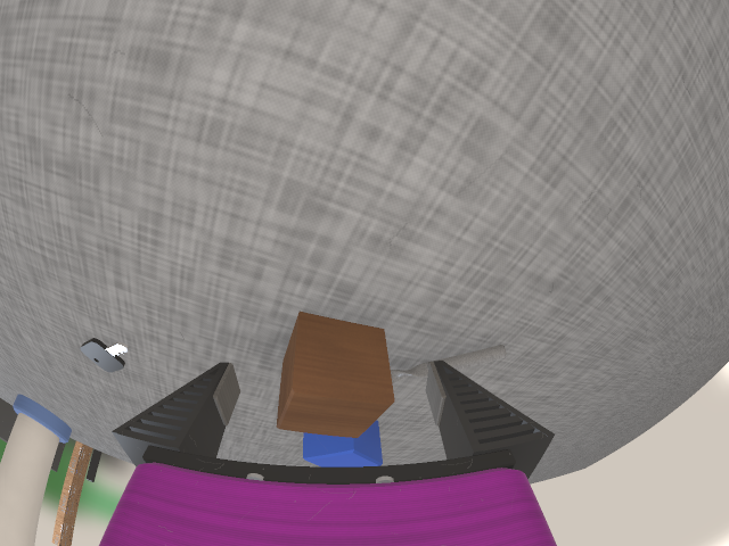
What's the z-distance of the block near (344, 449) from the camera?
I'd estimate 5.7 inches.

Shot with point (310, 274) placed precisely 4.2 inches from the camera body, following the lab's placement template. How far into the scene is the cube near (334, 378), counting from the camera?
That's 3.9 inches.

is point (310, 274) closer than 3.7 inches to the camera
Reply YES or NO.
NO

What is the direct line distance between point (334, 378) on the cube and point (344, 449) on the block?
2.8 inches

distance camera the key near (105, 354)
5.1 inches.

